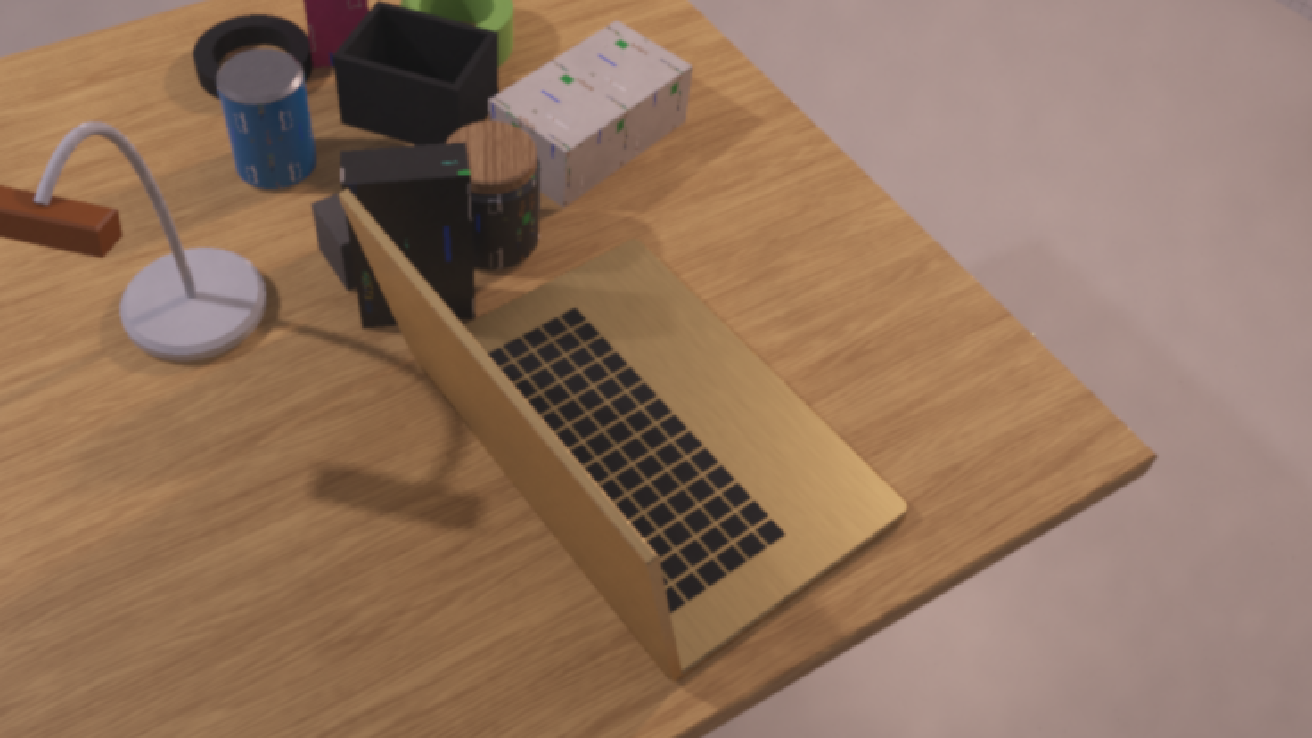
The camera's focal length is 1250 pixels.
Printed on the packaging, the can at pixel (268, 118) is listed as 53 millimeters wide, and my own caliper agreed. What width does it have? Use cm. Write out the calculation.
True size = 5.3 cm (from the question)
So the width is 5.3 cm.
